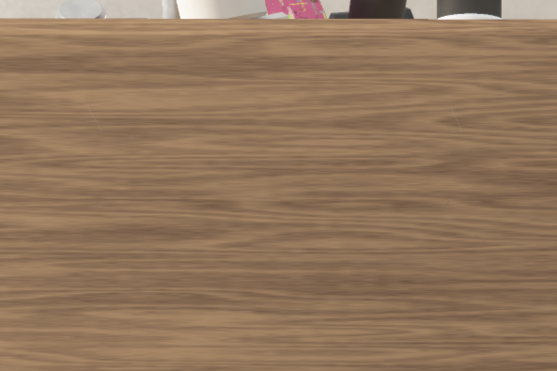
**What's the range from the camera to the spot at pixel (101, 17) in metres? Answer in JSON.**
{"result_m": 2.29}

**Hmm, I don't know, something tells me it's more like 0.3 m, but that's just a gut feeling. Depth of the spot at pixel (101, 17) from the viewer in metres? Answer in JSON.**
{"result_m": 2.29}

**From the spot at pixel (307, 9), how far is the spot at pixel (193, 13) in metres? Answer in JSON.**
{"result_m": 0.38}

